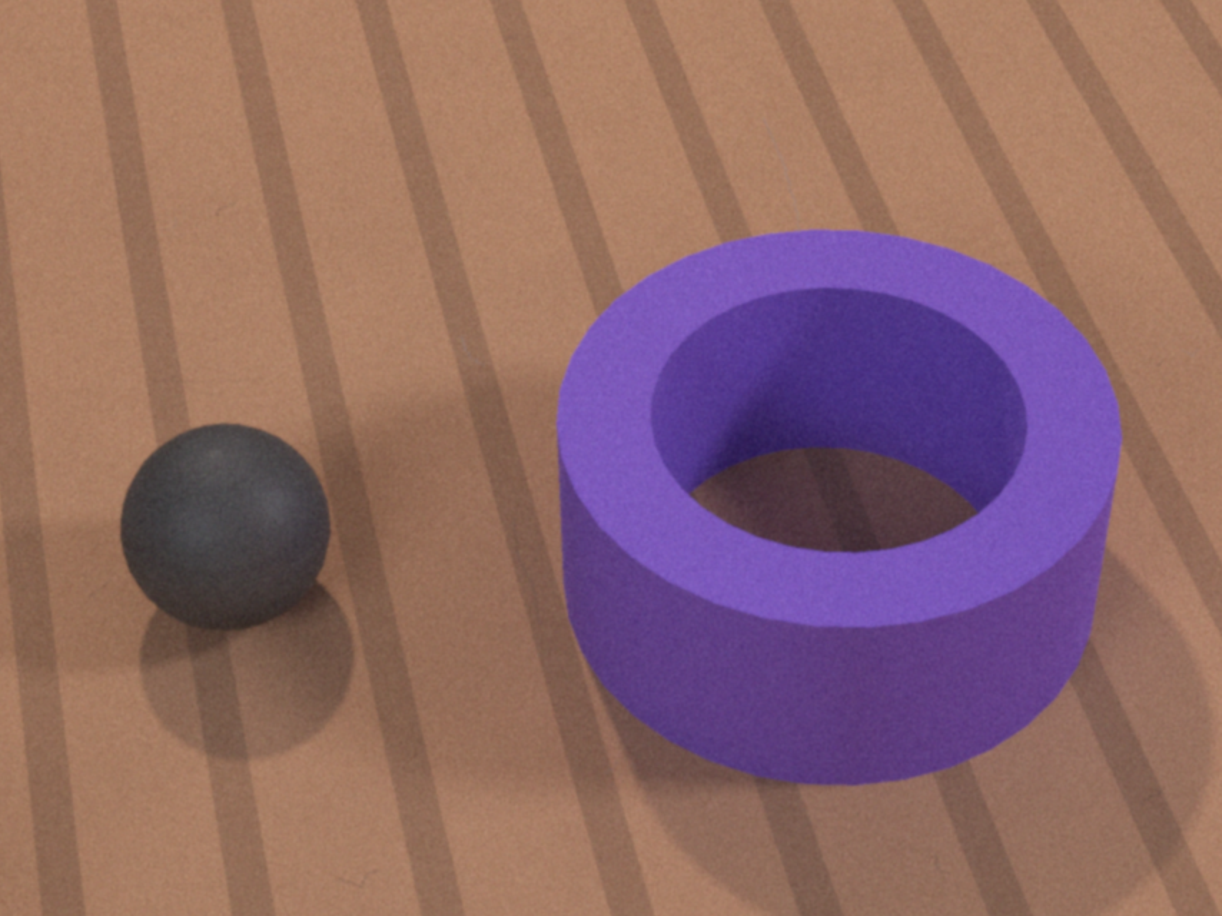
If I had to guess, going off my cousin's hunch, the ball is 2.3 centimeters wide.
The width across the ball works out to 4.2 centimeters.
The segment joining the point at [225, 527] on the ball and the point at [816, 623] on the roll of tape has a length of 12.1 centimeters.
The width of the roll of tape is 10.8 centimeters.
